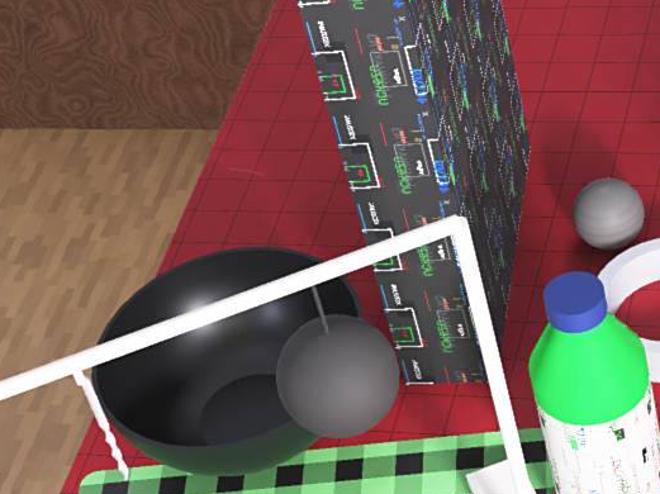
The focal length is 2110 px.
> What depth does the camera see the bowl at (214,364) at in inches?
49.7 inches
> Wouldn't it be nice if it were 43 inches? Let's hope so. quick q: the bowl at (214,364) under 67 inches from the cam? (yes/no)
yes
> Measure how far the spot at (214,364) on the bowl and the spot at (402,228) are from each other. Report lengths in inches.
7.2 inches
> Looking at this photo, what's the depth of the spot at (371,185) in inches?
44.2 inches
